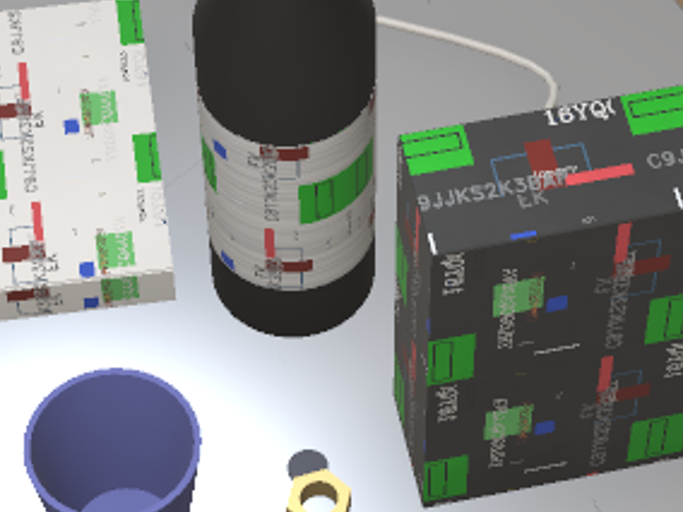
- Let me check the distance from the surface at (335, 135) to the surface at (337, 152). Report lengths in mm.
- About 13mm
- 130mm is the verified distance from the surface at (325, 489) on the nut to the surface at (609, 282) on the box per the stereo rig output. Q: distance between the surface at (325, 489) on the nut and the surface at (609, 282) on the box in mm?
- 130mm
